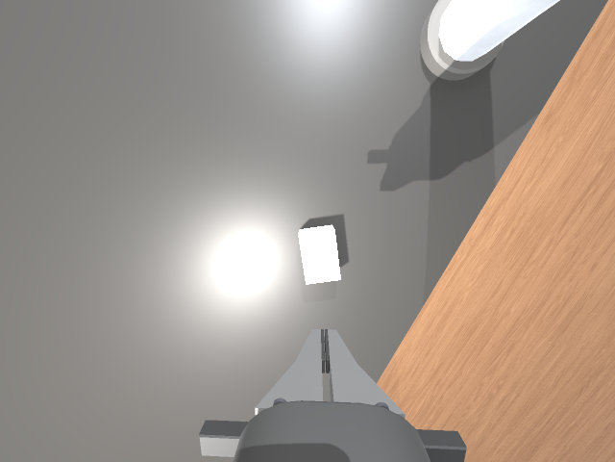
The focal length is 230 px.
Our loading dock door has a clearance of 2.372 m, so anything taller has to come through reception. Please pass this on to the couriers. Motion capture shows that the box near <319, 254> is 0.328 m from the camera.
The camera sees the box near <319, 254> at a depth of 0.328 m.
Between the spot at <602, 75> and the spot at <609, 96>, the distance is 0.111 m.
